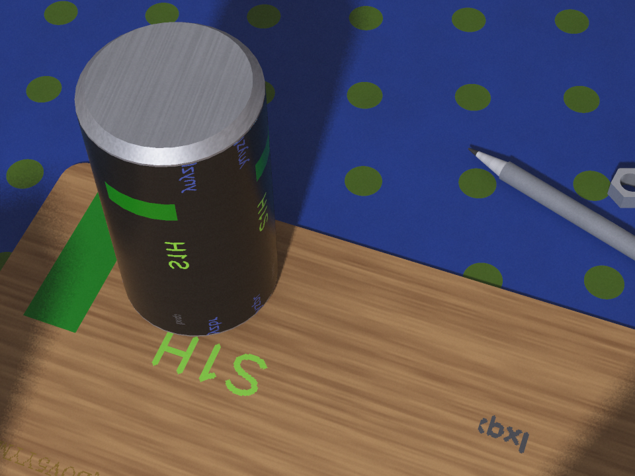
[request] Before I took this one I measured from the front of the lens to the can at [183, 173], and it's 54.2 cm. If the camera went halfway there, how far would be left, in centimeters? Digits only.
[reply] 27.1
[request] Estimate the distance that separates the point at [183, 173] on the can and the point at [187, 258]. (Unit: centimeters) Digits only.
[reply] 7.1
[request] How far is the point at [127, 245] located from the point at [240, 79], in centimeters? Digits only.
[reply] 11.3
